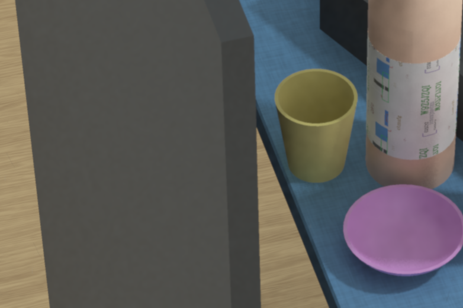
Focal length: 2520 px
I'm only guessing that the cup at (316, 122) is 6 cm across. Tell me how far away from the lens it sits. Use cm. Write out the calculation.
Actual size ≈ 6.3 cm
Edge pixels: (281, 132), (353, 118)
Size in pixels = √((353 − 281)² + (132 − 118)²) = 73 px
Distance from the camera = focal length × actual size ÷ size in pixels = 2520 × 6.3 ÷ 73 = 217.5 cm
